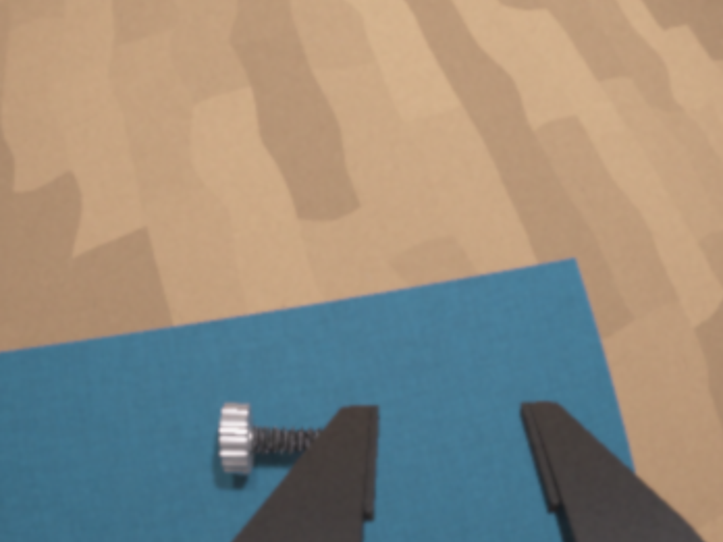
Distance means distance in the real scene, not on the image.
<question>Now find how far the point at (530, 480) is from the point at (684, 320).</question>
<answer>0.178m</answer>
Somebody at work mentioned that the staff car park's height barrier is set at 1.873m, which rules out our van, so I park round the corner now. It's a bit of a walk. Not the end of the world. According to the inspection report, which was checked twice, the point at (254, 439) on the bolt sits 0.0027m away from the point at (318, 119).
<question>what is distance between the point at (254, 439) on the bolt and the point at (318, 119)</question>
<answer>0.0027m can't be right. It looks like about 0.219m.</answer>
